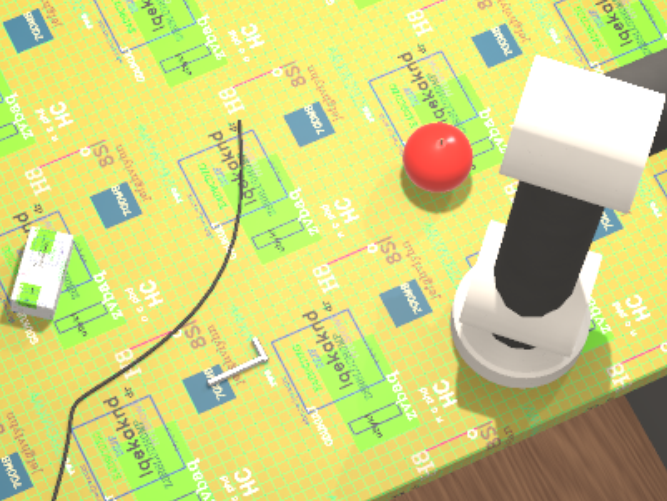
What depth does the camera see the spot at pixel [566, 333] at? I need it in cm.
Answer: Around 283 cm
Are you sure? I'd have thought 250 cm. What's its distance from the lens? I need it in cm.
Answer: Around 283 cm
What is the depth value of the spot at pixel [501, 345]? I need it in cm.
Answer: Around 291 cm
